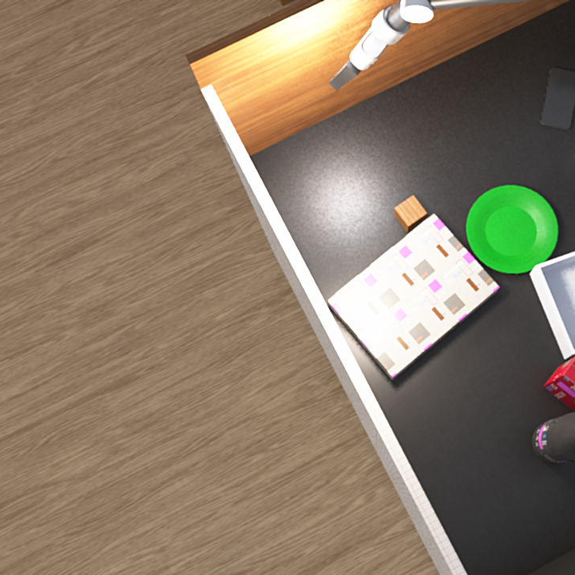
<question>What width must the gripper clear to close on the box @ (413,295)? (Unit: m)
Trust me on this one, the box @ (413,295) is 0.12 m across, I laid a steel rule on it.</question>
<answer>0.12 m</answer>
